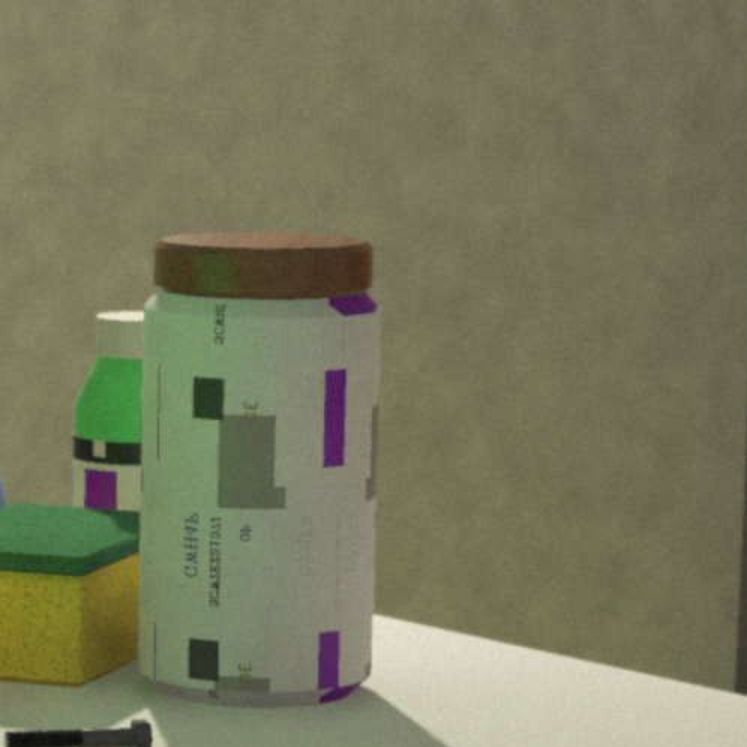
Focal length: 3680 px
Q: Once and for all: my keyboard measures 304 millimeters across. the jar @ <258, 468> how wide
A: 69 millimeters
